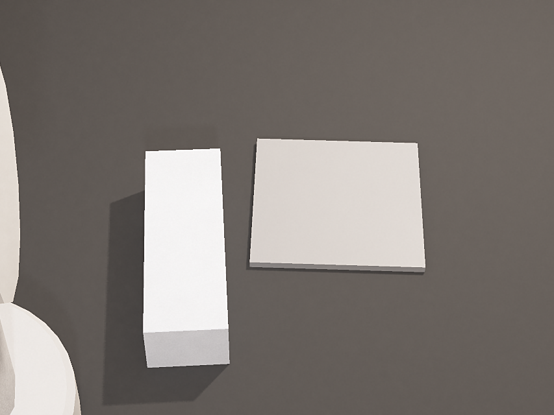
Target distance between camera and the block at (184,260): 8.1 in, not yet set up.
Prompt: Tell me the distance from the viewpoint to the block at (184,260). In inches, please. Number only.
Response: 26.7

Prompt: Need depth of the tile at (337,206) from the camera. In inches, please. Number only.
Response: 29.3

